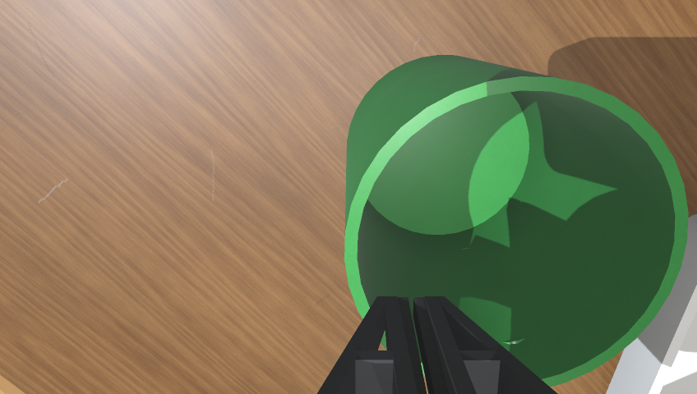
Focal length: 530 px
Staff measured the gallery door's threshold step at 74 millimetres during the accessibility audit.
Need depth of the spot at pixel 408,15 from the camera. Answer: about 212 millimetres
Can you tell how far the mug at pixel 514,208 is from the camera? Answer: about 222 millimetres
